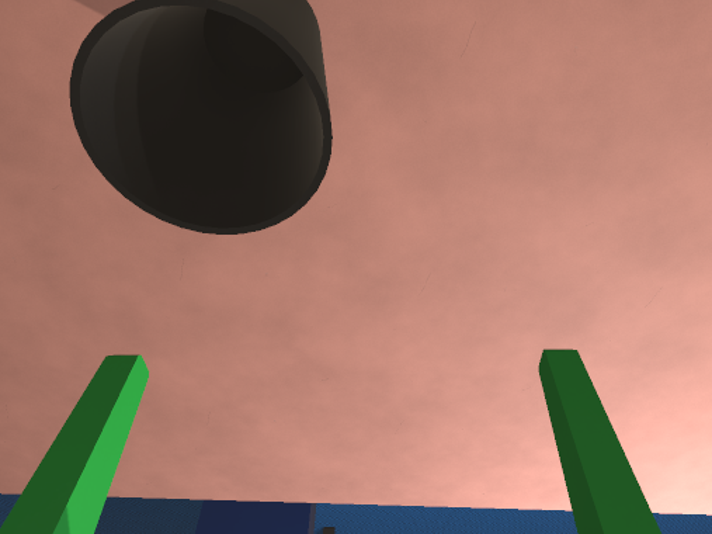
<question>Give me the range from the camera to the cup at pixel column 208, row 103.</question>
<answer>24.8 centimeters</answer>
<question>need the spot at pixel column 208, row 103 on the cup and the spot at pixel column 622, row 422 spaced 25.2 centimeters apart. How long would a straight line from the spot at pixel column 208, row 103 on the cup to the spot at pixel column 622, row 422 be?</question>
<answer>40.6 centimeters</answer>
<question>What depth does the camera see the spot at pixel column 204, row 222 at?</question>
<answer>20.2 centimeters</answer>
